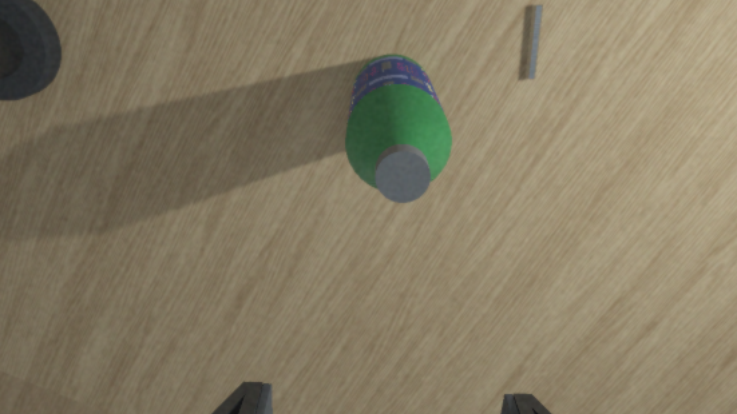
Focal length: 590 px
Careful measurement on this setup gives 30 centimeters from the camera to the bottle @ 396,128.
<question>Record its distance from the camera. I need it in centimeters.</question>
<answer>30 centimeters, going by the figure you gave.</answer>
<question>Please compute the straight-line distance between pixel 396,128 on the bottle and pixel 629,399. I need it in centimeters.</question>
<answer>41.9 centimeters</answer>
